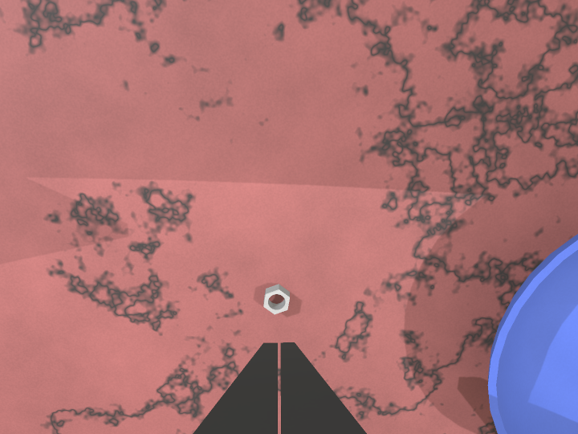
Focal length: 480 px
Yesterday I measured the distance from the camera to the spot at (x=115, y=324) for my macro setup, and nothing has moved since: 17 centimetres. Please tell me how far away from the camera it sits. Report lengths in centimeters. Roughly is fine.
17 centimetres

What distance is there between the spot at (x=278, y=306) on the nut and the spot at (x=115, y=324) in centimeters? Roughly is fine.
6 centimetres

